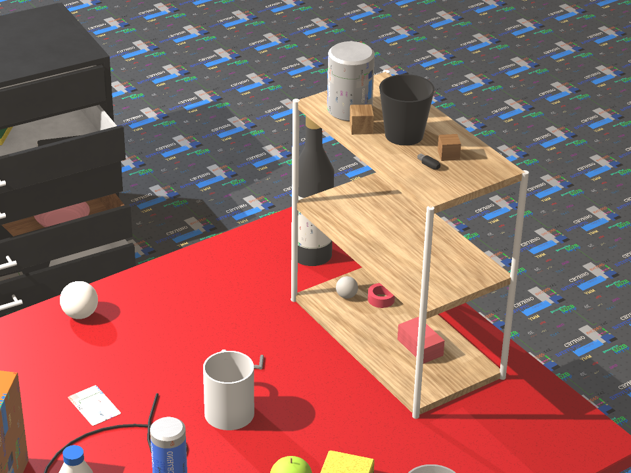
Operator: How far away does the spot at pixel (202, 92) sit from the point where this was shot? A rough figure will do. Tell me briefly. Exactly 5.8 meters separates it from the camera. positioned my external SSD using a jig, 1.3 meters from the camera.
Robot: Using the given value, 5.8 meters.
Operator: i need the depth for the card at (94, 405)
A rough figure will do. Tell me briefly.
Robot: 3.3 meters.
